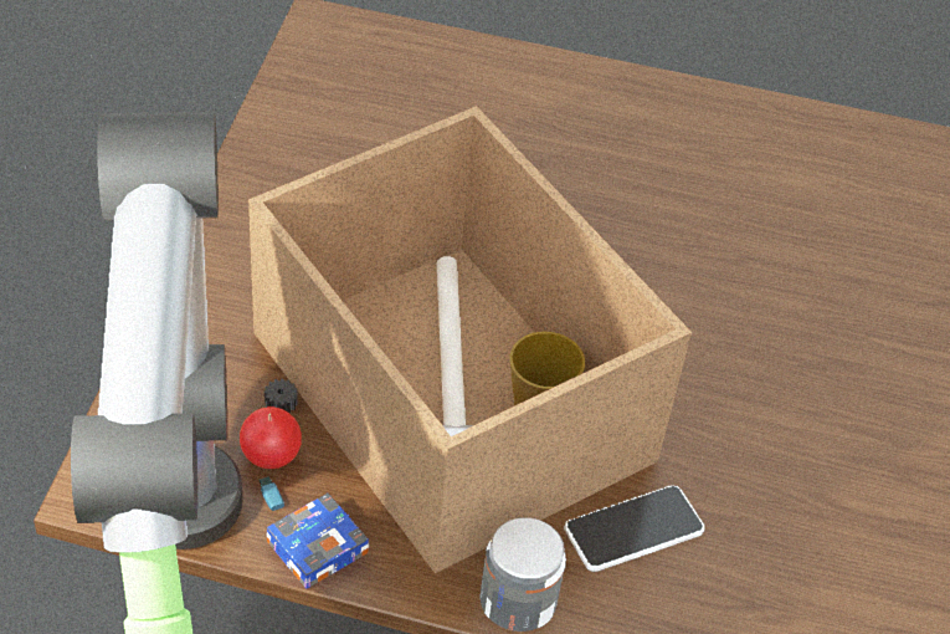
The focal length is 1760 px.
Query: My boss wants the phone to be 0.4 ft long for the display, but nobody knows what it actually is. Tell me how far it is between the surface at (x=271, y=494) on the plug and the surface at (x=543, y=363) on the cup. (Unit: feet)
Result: 1.2
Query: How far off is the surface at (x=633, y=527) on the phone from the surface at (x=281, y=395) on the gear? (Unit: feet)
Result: 1.4
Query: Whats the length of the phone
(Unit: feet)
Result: 0.5
